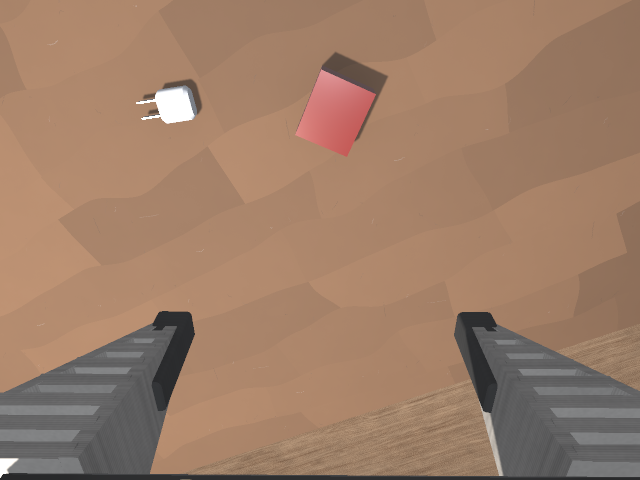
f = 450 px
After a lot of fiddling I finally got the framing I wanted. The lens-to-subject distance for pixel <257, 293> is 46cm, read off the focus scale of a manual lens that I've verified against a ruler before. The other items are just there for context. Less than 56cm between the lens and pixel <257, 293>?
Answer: yep
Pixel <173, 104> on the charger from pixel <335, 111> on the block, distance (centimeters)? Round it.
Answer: ~13cm
